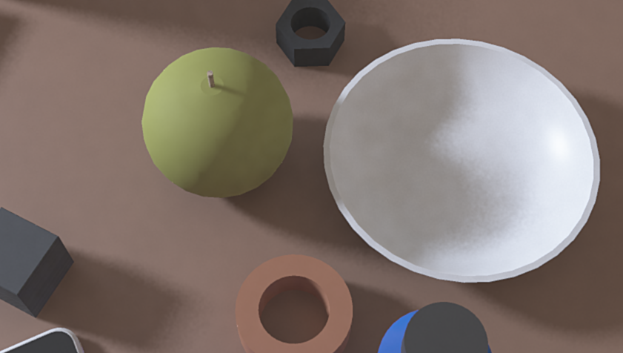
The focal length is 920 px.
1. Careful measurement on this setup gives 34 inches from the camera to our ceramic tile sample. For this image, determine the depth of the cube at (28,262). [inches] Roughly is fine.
16 inches.
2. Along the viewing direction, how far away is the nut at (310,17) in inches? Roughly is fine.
20 inches.
